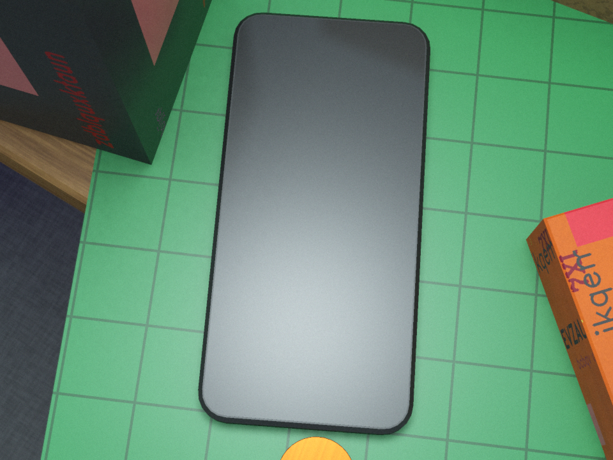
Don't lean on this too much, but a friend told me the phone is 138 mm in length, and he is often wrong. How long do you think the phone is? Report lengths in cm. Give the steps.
Depth ≈ 35.0 cm
Edge pixels: (303, 429), (332, 17)
Span in the image = sqrt((332 - 303)^2 + (429 - 17)^2) = 413 px
Focal length ≈ 1040 px
Physical span = depth * span in the image / focal length = 35.0 * 413 / 1040 = 13.9 cm
